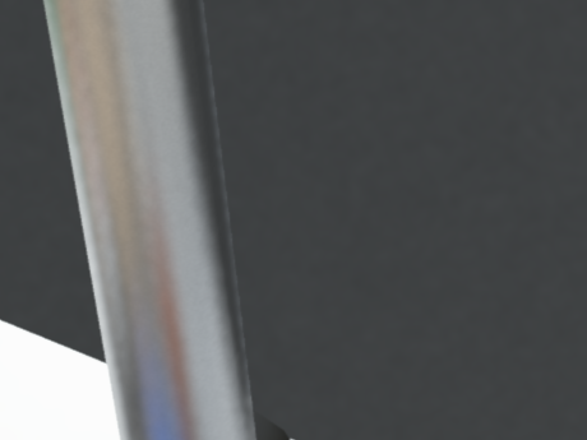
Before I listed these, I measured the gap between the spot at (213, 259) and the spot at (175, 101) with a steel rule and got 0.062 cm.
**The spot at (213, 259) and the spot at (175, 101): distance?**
Roughly 0.062 m. The 0.062 cm figure must have the wrong number or unit.

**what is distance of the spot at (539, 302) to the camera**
2.124 m

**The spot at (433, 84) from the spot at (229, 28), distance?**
0.21 m

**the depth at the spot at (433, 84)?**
2.333 m

